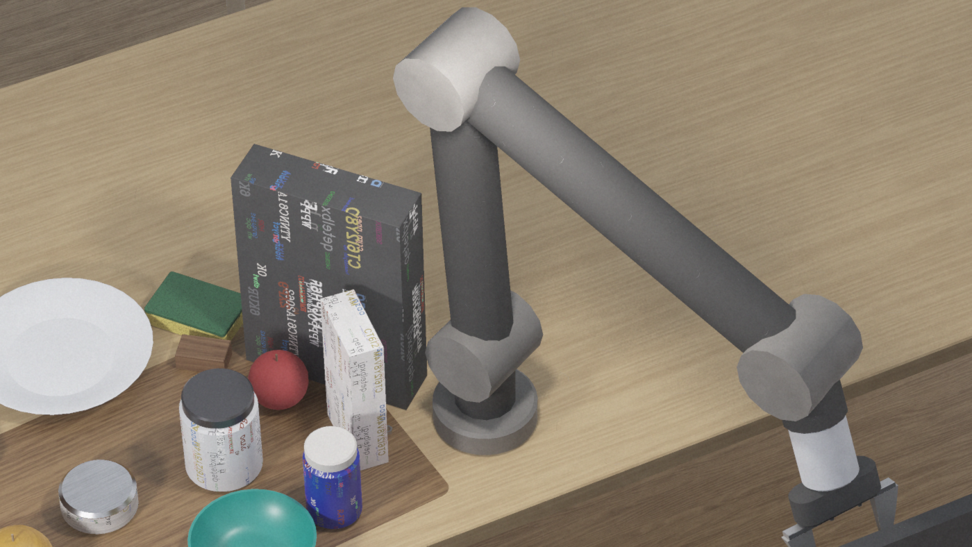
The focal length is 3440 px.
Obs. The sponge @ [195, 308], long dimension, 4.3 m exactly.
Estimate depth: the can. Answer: Approximately 3.7 m
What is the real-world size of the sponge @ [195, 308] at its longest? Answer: I think there's been a mix-up: it looks like 0.1 m, not 4.3 m.
